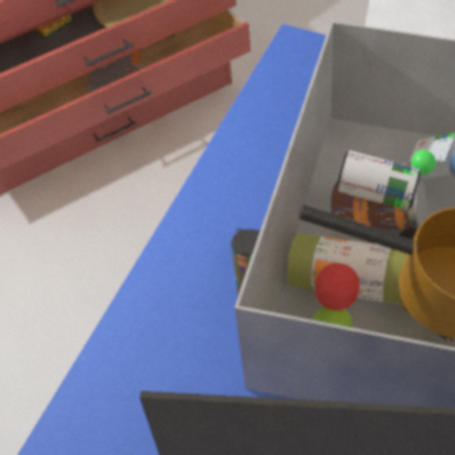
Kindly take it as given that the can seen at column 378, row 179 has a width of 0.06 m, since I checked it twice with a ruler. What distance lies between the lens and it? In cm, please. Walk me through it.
Actual size = 6.0 cm (your figure)
Edge pixels: (372, 200), (383, 160)
Apparent size = √((383 − 372)² + (200 − 160)²) = 41 px
Focal length ≈ 890 px
Distance from the camera = focal length × actual size ÷ apparent size = 890 × 6.0 ÷ 41 = 130.2 cm
